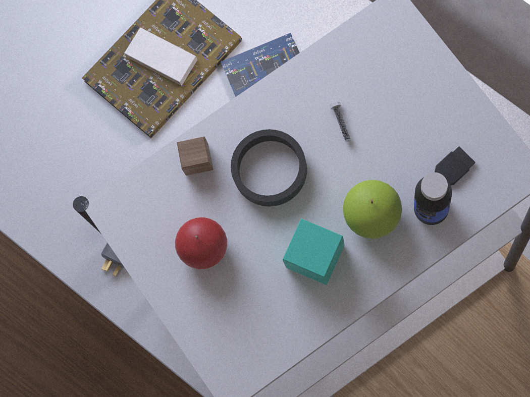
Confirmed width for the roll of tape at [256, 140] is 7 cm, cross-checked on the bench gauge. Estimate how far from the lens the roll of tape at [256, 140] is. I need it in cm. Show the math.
True size = 7.0 cm (your figure)
Endpoints: (232, 177), (305, 158)
Size in the image = sqrt((305 - 232)**2 + (177 - 158)**2) = 75 px
Focal length ~ 1220 px
Depth = focal length * true size / size in the image = 1220 * 7.0 / 75 = 113.9 cm
